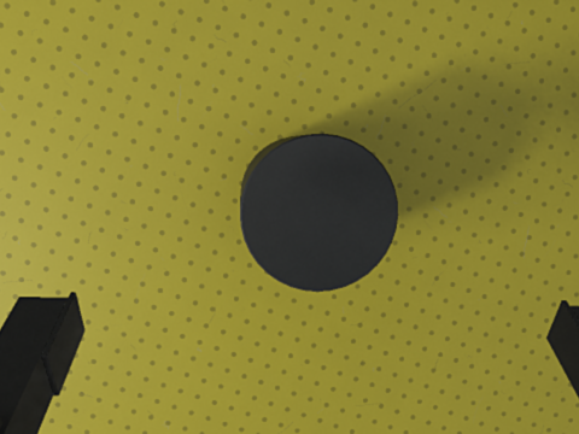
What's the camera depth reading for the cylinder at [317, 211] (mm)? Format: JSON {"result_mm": 177}
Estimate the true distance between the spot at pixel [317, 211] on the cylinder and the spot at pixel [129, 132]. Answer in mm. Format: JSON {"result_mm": 102}
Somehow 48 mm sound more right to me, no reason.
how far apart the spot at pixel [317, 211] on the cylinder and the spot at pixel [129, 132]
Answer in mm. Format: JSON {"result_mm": 102}
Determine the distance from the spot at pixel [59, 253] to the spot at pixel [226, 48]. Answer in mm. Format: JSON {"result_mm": 114}
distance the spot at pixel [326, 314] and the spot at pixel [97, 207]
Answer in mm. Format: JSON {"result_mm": 112}
